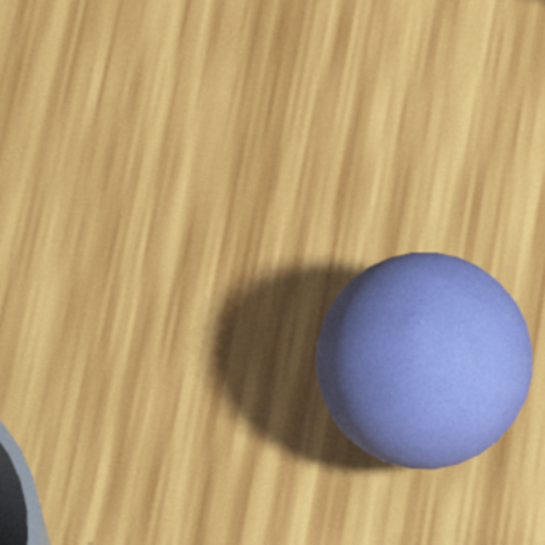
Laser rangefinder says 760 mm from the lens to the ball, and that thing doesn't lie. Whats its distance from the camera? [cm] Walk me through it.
Depth: about 76.0 cm (given)
Answer: 76.0 cm
